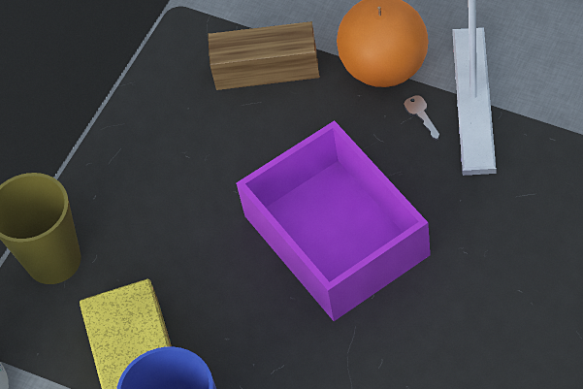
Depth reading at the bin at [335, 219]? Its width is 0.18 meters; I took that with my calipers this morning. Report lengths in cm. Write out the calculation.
Actual size ≈ 18.0 cm (as stated)
Endpoints: (281, 154), (389, 282)
Size in pixels = √((389 − 281)² + (282 − 154)²) = 167 px
Focal length ≈ 1510 px
Depth = focal length × actual size ÷ size in pixels = 1510 × 18.0 ÷ 167 = 162.8 cm
